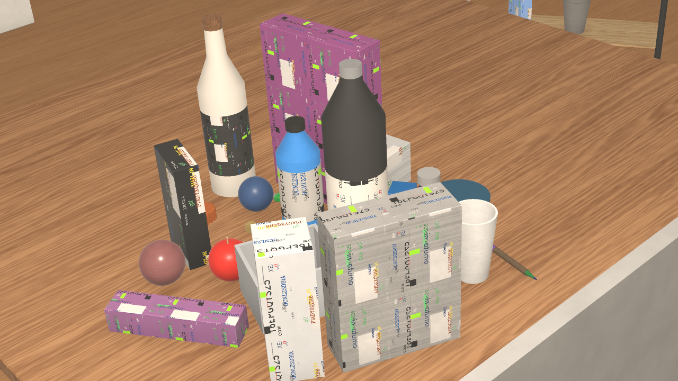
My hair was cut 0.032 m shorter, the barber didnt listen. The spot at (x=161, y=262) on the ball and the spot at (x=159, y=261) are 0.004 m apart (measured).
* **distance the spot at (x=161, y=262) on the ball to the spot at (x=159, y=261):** 0.004 m
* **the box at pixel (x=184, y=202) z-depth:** 1.64 m
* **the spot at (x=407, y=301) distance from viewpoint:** 1.44 m
